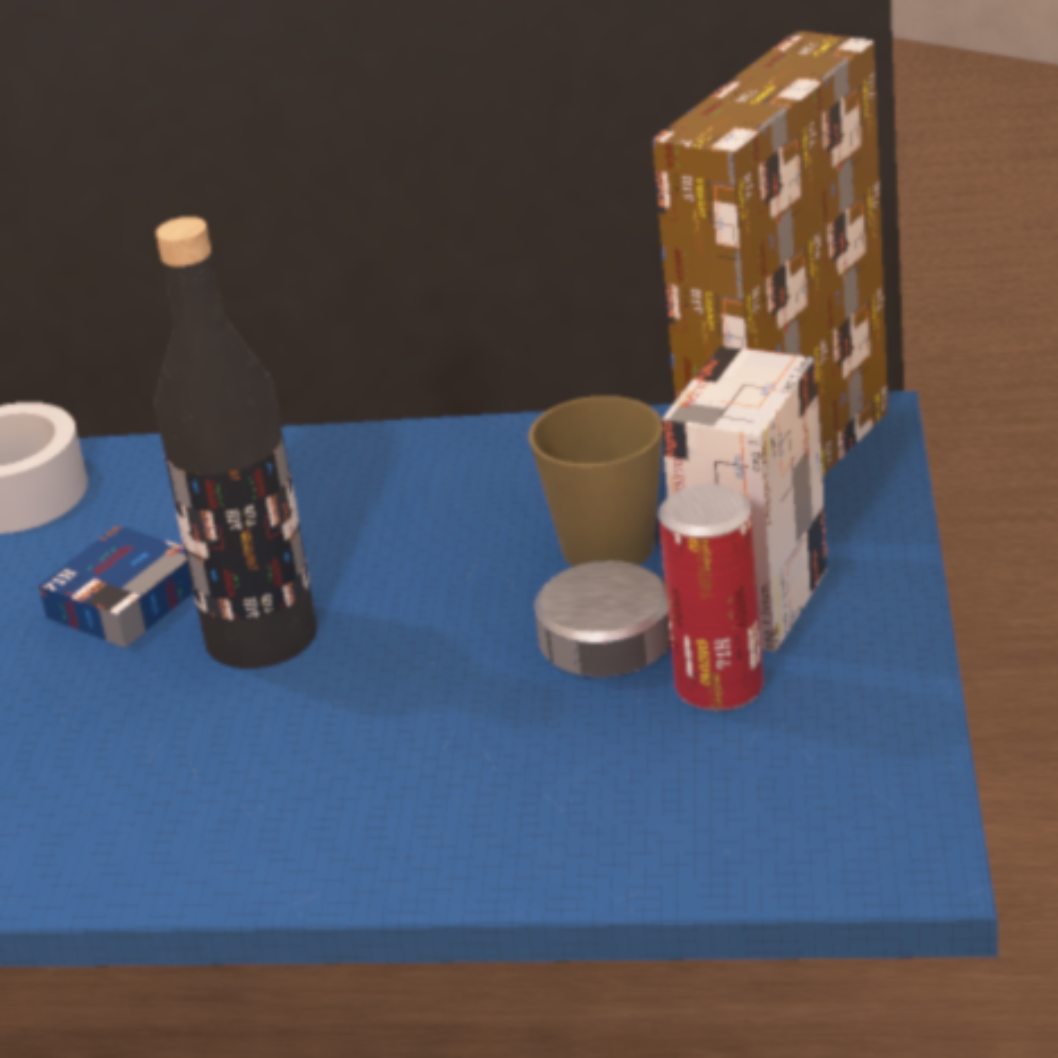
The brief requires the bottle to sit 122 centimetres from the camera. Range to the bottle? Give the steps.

Real size ≈ 7.3 cm
Endpoints: (166, 454), (281, 431)
Size in the image = √((281 - 166)² + (454 - 431)²) = 117 px
Focal length ≈ 2390 px
Depth = focal length × real size / size in the image = 2390 × 7.3 / 117 = 149.1 cm
